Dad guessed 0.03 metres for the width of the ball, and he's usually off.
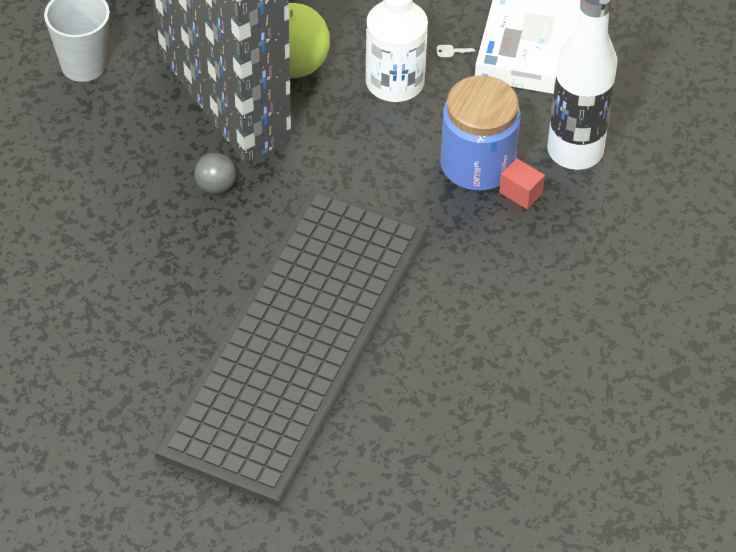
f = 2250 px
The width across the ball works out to 0.04 metres.
